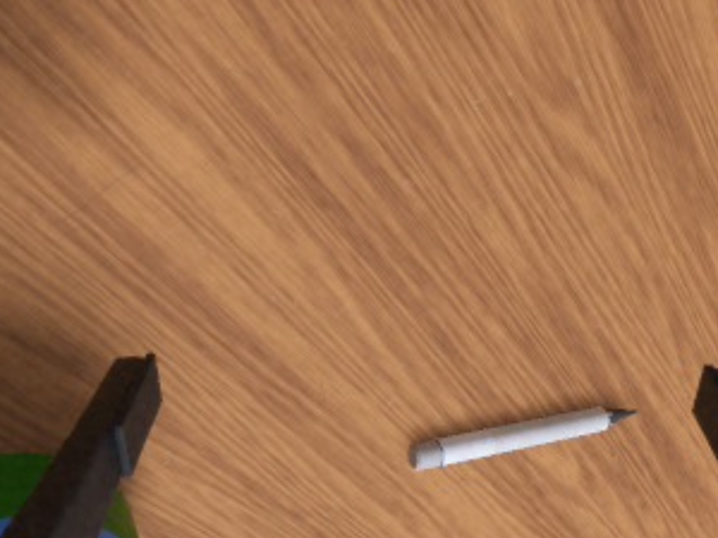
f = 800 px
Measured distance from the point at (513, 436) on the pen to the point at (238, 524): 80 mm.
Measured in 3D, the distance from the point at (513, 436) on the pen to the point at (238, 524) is 80 mm.
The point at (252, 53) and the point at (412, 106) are 38 mm apart.
